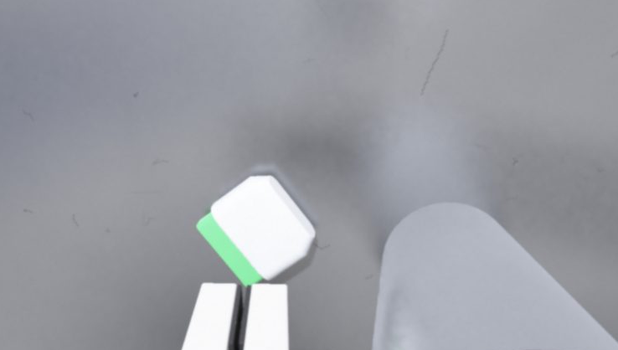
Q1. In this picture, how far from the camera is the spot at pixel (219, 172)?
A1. The depth is 215 mm.

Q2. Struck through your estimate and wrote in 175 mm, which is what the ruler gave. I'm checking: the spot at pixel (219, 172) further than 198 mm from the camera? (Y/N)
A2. N.

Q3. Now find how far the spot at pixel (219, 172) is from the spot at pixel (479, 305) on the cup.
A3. It comes to 93 mm.

